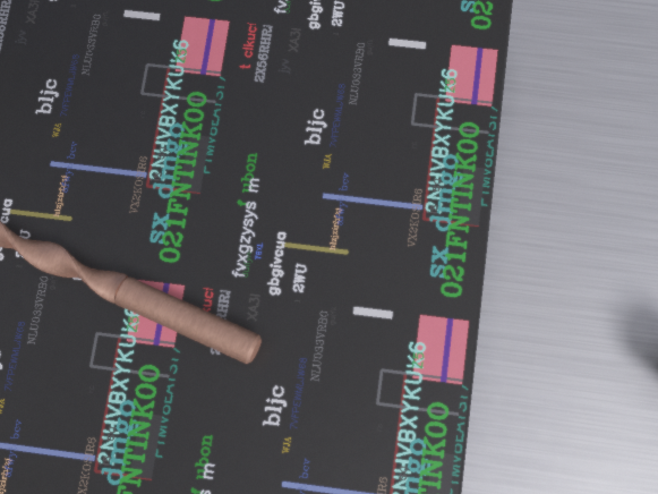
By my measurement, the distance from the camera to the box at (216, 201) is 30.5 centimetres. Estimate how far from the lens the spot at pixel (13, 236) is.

29.8 centimetres.

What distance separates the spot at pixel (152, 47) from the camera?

31.8 centimetres.

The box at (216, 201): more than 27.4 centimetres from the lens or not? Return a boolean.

True

